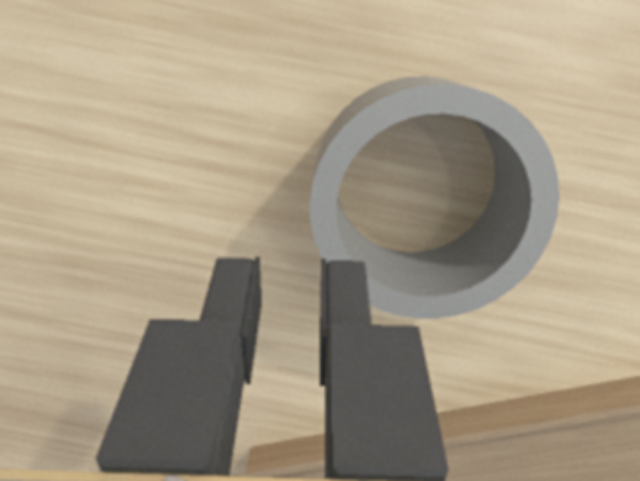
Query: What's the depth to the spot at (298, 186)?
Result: Maybe 24.9 centimetres.
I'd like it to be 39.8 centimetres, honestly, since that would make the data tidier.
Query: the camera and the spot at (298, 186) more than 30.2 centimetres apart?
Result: no
